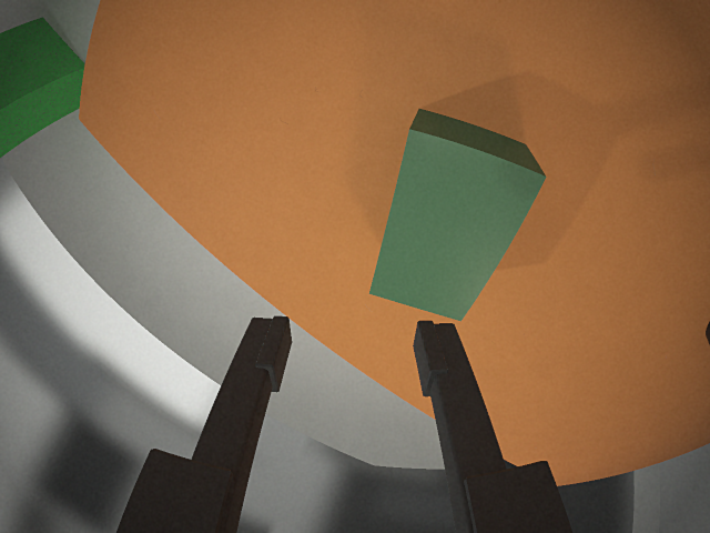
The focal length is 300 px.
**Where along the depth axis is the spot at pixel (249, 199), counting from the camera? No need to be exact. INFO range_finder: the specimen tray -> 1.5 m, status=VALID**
0.21 m

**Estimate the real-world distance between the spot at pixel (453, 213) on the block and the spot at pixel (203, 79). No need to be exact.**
0.18 m

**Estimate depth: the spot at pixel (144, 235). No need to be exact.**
1.77 m

